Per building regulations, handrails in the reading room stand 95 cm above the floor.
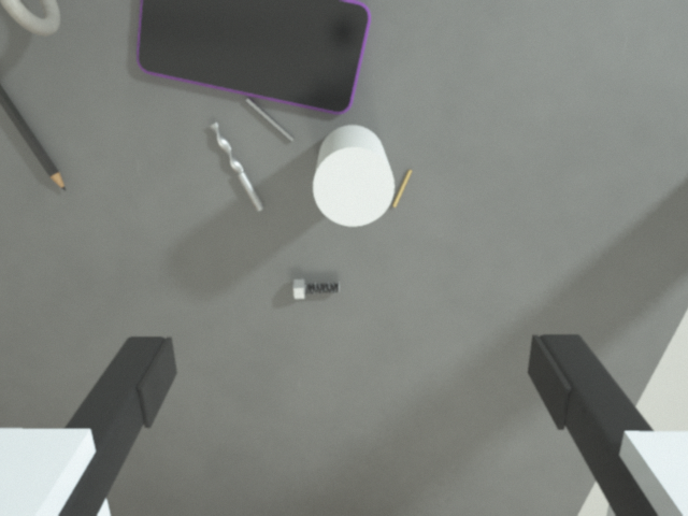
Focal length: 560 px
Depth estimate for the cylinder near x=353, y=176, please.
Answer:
~34.1 cm
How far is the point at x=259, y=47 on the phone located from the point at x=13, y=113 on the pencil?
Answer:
~19.3 cm
